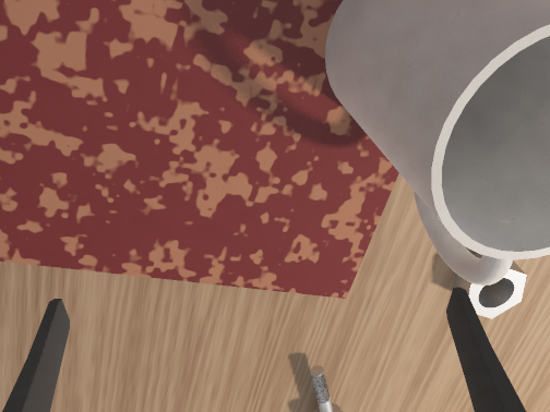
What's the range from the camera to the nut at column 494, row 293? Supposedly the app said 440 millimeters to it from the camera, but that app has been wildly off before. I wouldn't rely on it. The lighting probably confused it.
Approximately 335 millimeters.
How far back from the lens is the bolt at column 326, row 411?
Approximately 349 millimeters.
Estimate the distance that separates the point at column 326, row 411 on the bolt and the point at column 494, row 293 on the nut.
Approximately 119 millimeters.
